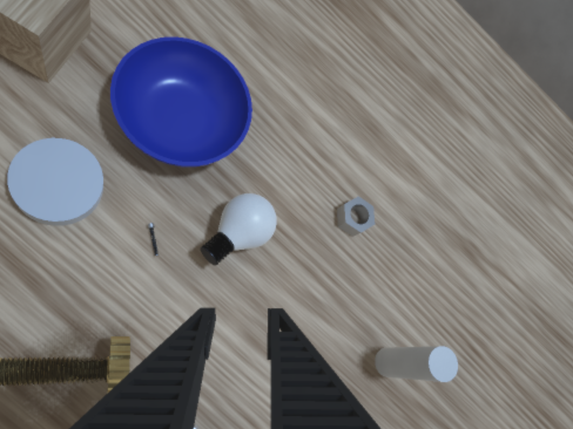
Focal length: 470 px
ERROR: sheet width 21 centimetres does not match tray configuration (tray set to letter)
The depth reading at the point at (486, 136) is 46 centimetres.
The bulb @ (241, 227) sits 31 centimetres from the camera.
